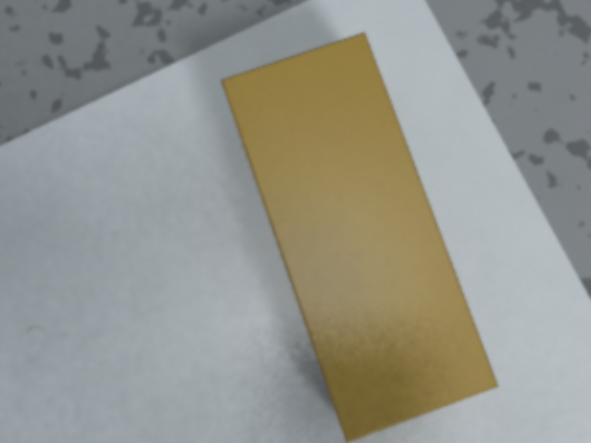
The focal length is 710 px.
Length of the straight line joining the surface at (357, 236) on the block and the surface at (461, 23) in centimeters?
10.8 cm
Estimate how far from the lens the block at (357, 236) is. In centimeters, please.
22.3 cm
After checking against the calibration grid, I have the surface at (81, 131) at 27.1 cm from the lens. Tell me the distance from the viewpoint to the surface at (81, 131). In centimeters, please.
27.1 cm
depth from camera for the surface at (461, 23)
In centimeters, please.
27.1 cm
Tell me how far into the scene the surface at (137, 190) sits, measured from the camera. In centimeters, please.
26.6 cm
